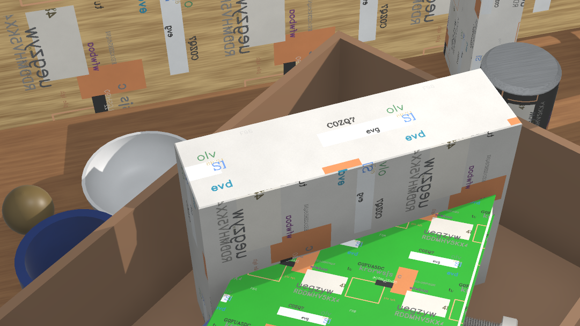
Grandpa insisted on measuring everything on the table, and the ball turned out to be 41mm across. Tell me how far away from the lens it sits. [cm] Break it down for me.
Physical size: about 4.1 cm, as given
Edges: (5, 221), (47, 192)
Size in the image = sqrt((47 - 5)^2 + (221 - 192)^2) = 51 px
Focal length: about 930 px
Distance from the camera = focal length * physical size / size in the image = 930 * 4.1 / 51 = 74.8 cm
